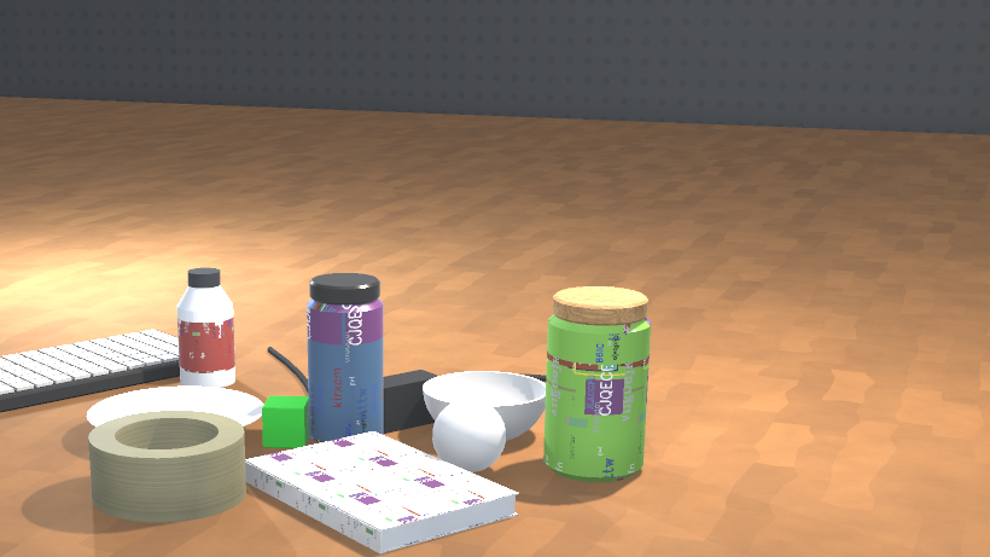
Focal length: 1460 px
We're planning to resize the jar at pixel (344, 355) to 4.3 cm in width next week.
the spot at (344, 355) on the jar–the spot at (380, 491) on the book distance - 15.3 cm.
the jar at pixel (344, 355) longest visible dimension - 13 cm.
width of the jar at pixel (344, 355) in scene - 5.9 cm.
